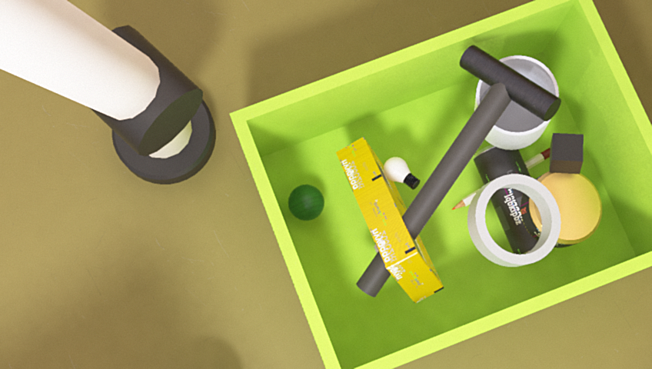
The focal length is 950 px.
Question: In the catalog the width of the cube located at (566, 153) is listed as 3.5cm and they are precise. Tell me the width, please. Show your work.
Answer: Physical size = 3.5 cm (given)
There's nothing to calculate: the width is 3.5 cm.
